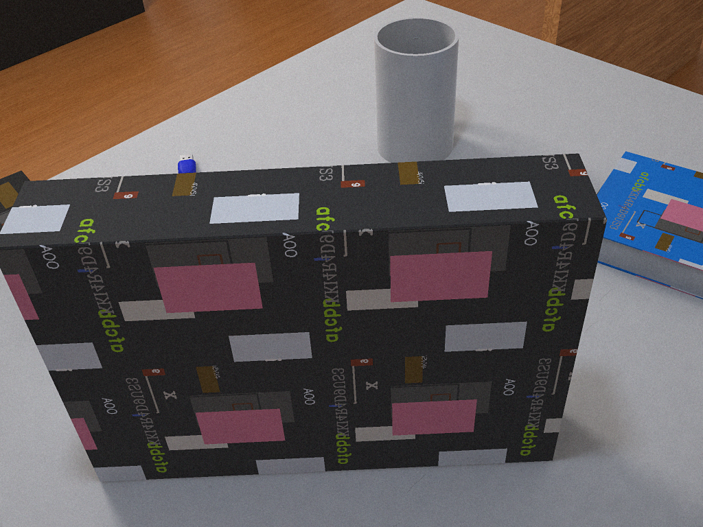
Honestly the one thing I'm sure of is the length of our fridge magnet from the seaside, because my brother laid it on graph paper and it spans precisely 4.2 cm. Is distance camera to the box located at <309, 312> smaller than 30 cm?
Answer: No
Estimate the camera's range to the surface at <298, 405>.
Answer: I'd say 44.3 cm.
